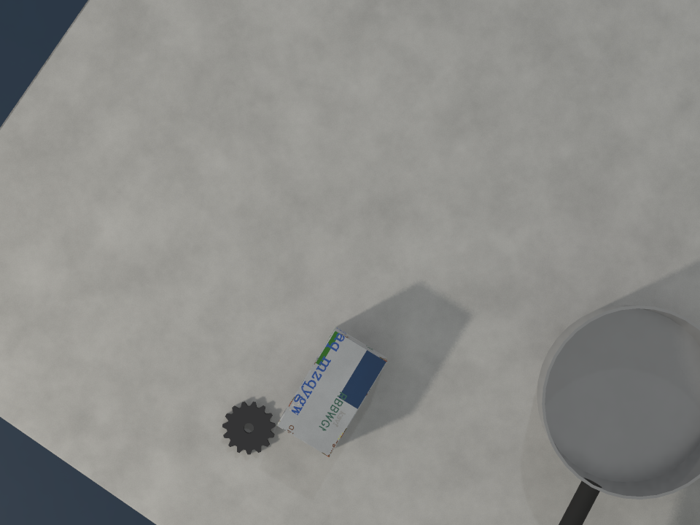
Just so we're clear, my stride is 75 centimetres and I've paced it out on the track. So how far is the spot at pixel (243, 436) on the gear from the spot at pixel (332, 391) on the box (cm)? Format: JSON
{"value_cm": 13}
